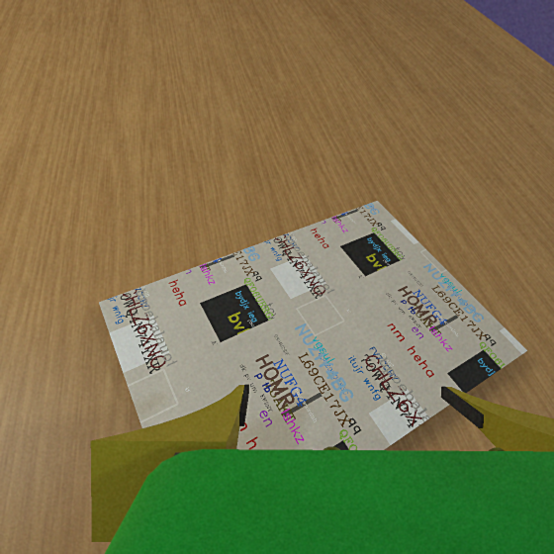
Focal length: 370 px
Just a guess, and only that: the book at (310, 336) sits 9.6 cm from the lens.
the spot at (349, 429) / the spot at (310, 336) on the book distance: 5.7 cm
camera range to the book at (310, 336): 22.4 cm
